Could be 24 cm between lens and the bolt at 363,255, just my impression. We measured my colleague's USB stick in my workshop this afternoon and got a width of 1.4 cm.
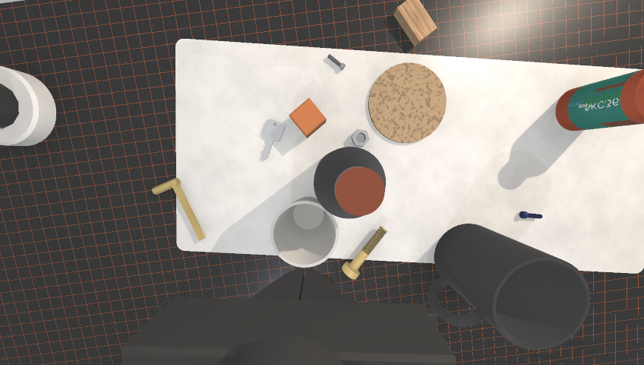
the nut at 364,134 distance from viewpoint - 28.6 cm
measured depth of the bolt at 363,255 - 29.4 cm
